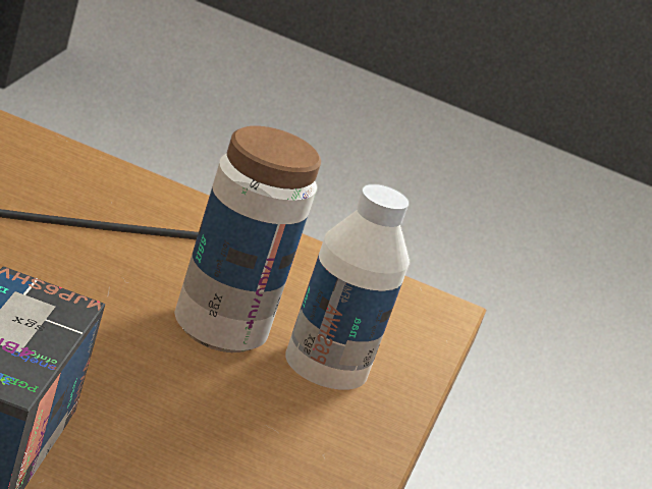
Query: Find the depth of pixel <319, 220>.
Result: 284.3 cm
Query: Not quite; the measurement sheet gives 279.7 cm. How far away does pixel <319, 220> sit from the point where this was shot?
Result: 279.7 cm
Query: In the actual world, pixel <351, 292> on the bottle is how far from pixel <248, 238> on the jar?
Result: 7.2 cm
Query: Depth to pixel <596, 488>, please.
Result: 232.2 cm
